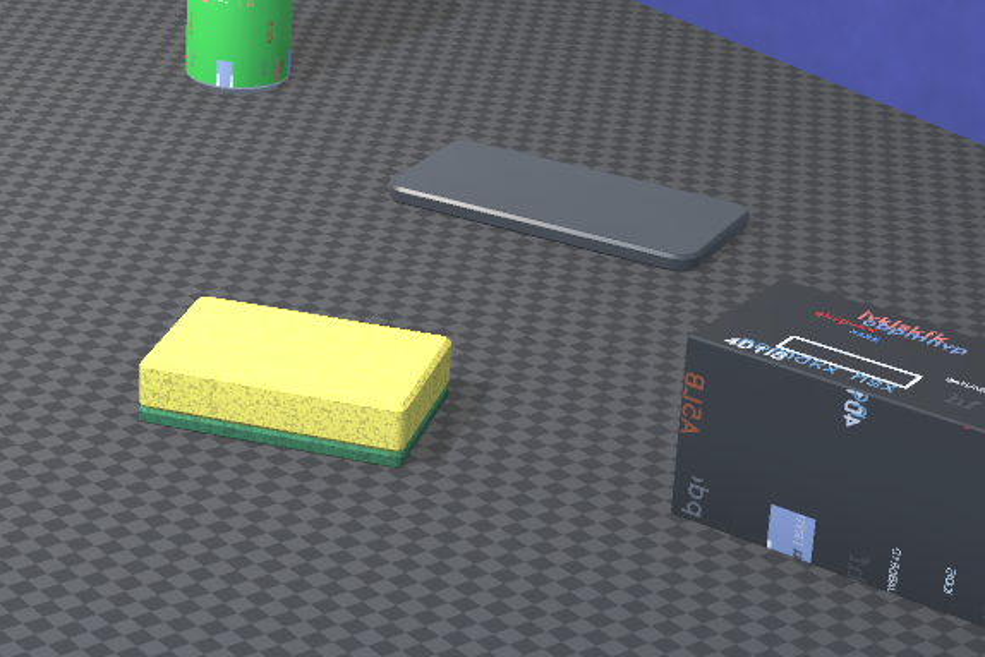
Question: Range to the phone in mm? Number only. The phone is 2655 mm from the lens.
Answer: 2655

